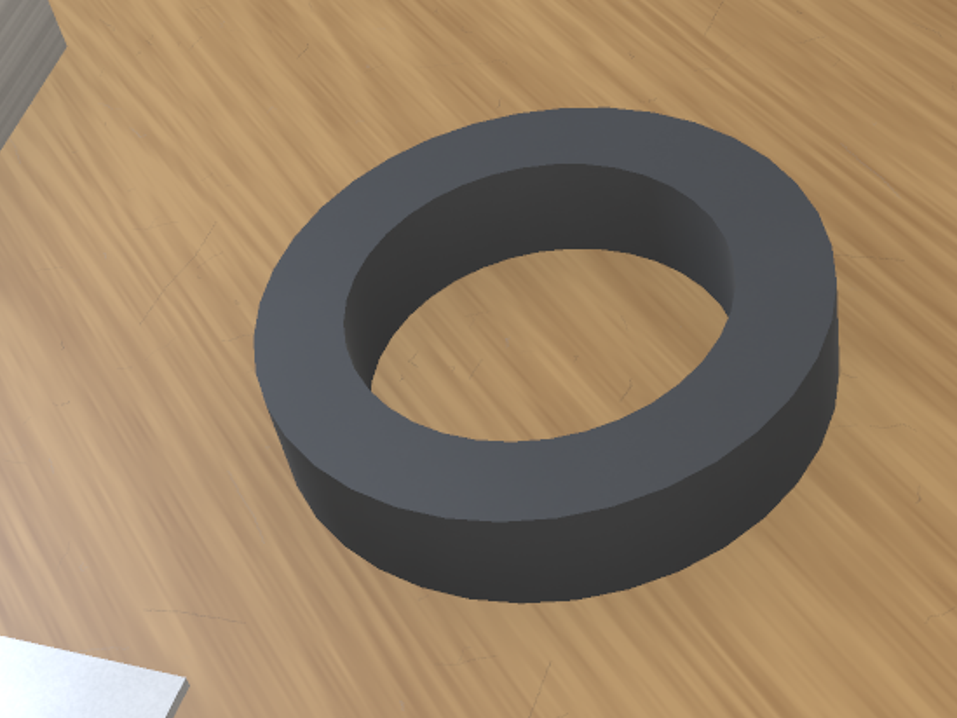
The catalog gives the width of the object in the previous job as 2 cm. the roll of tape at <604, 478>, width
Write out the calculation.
Depth ≈ 32.7 cm
Opposite edges: (283, 445), (834, 262)
Span in the image = sqrt((834 - 283)^2 + (445 - 262)^2) = 581 px
Focal length ≈ 1760 px
True span = depth * span in the image / focal length = 32.7 * 581 / 1760 = 10.8 cm
